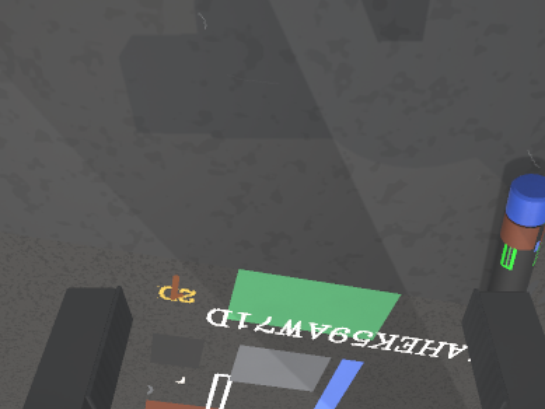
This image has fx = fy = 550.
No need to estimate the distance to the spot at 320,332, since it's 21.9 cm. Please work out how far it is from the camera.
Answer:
21.9 cm.
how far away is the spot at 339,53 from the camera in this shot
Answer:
13.7 cm.
